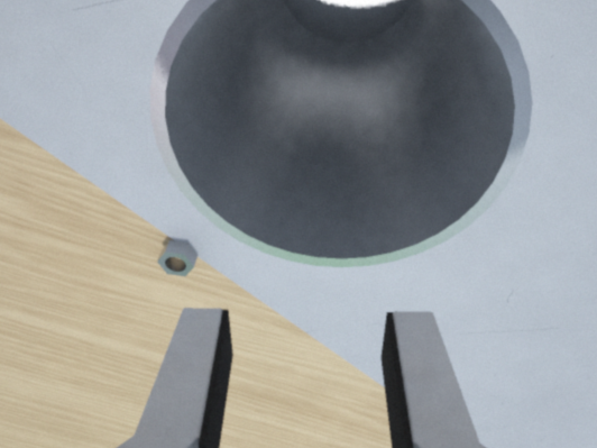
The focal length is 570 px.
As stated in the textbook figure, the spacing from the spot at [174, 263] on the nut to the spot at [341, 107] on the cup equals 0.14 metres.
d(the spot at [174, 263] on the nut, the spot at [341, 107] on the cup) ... 0.14 metres
